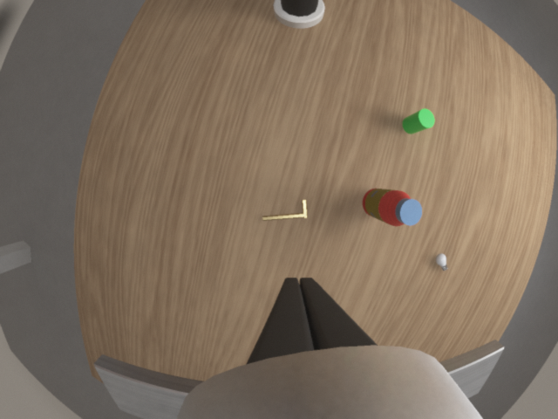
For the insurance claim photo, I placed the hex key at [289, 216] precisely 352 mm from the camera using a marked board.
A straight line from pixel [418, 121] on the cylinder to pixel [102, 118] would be 567 mm long.
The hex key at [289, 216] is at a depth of 352 mm.
